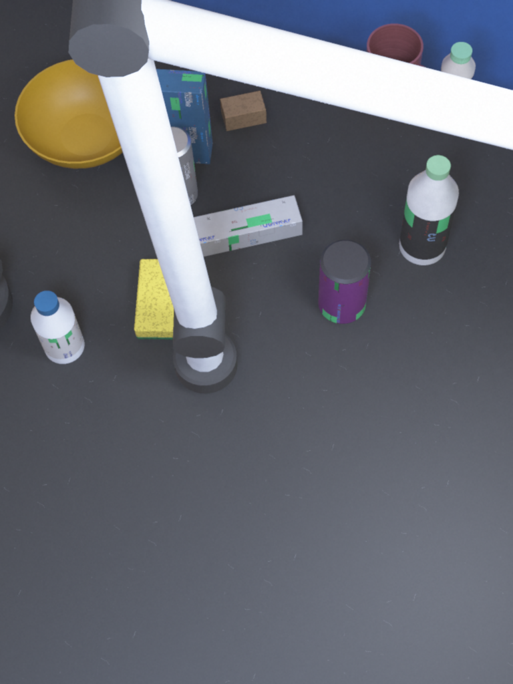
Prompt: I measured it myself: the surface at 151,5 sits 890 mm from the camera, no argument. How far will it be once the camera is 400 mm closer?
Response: 490 mm

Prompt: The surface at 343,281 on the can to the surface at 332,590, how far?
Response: approximately 382 mm

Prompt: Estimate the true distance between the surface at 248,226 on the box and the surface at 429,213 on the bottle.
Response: approximately 257 mm

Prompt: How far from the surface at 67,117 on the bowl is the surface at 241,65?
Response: approximately 829 mm

